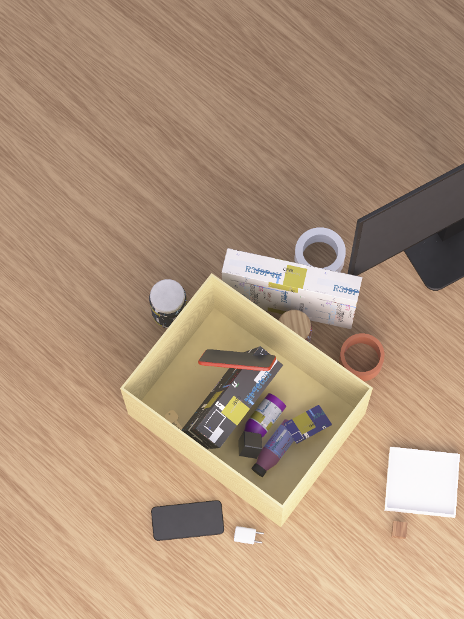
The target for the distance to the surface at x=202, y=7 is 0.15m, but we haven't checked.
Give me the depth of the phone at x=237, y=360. about 3.19m
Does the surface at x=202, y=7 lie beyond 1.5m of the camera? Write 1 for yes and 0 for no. 1
